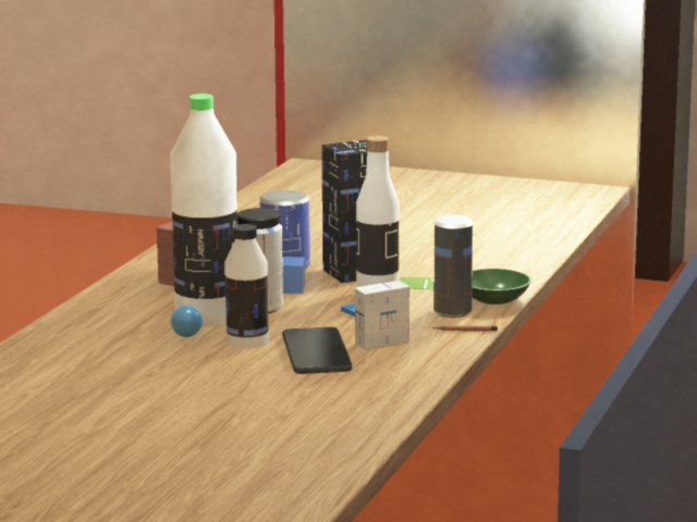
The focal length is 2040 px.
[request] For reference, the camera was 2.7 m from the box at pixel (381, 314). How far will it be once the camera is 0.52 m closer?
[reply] 2.18 m.
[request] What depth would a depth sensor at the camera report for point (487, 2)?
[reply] Around 3.48 m.
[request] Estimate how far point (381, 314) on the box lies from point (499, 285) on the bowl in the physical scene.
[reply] Around 0.29 m.
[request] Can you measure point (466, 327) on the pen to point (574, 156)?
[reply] Around 0.81 m.
